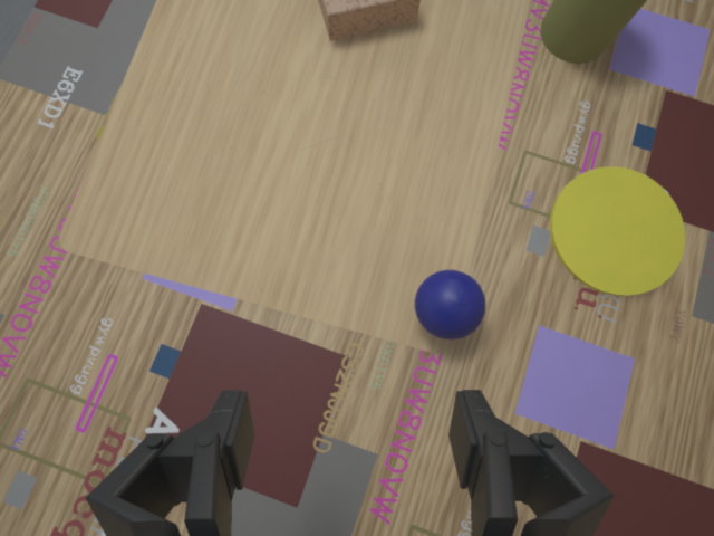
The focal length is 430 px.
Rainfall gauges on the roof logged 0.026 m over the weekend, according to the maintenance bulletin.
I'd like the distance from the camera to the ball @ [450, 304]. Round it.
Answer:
about 0.24 m
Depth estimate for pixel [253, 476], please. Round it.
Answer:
about 0.26 m
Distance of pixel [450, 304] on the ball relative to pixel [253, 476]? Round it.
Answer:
about 0.16 m
